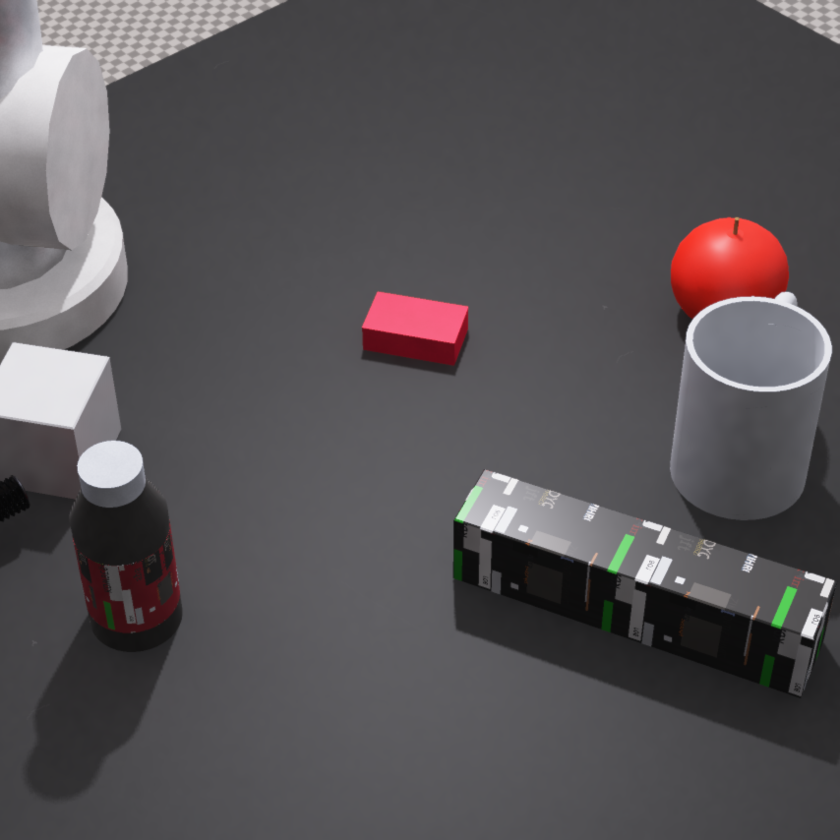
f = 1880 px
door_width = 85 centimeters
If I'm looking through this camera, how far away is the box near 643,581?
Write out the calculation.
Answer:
True size ≈ 17.6 cm
Opposite edges: (455, 518), (822, 641)
Size in pixels = √((822 − 455)² + (641 − 518)²) = 387 px
Distance from the camera = focal length × true size ÷ size in pixels = 1880 × 17.6 ÷ 387 = 85.5 cm
